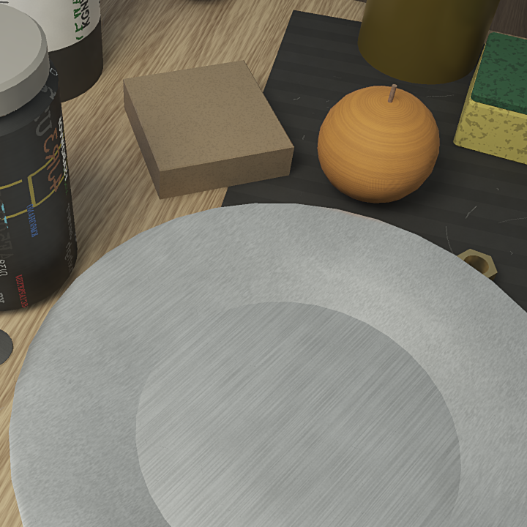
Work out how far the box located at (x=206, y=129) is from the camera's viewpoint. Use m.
About 0.452 m.
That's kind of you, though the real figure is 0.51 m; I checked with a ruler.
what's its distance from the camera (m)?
0.51 m.
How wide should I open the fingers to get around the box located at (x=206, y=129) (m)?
About 0.094 m.
